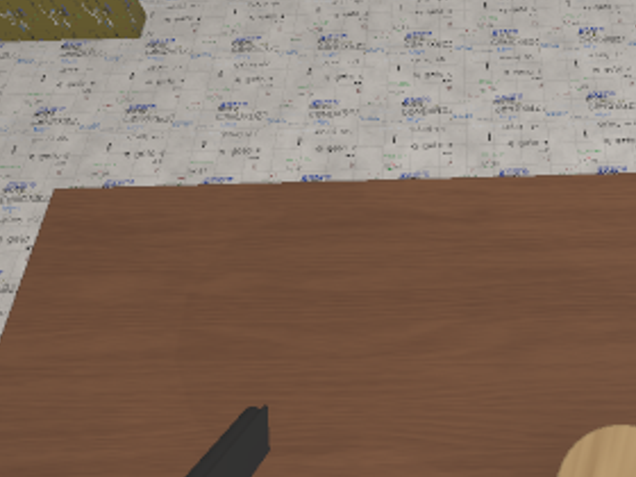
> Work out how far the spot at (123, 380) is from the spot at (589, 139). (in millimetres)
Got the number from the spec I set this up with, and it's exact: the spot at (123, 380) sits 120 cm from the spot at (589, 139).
1200 mm
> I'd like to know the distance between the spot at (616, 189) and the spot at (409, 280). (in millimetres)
100 mm
